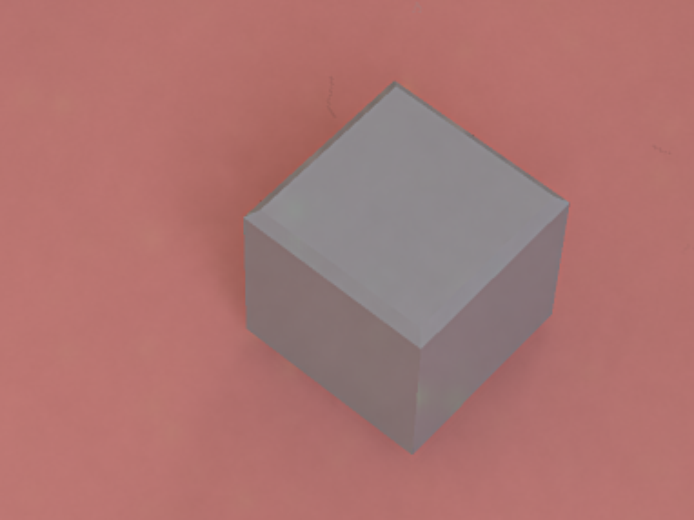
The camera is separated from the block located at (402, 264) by 29 cm.
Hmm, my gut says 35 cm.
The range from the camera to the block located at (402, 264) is 29 cm.
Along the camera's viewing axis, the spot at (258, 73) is 34 cm out.
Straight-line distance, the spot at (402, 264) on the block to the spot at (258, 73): 6 cm.
